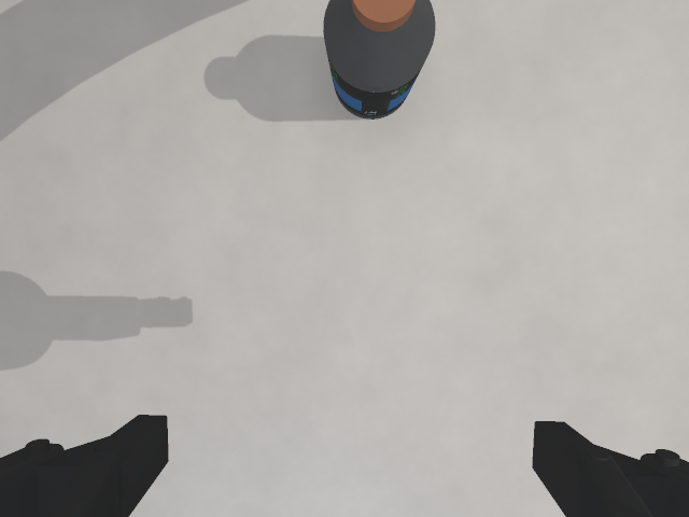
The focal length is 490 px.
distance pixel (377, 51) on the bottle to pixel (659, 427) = 40.1 centimeters.
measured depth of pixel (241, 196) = 41.1 centimeters.
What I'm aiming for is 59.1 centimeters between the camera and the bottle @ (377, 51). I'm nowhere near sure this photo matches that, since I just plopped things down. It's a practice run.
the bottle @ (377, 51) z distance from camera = 25.2 centimeters.
